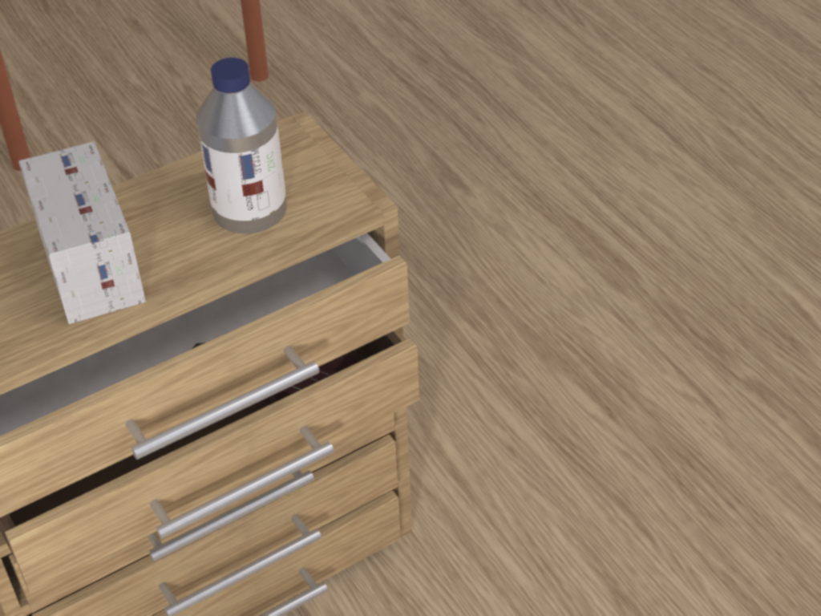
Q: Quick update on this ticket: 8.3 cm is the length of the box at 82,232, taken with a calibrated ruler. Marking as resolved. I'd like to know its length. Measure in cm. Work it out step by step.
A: Physical size = 8.3 cm, as given
No estimate is needed, so the answer is 8.3 cm.
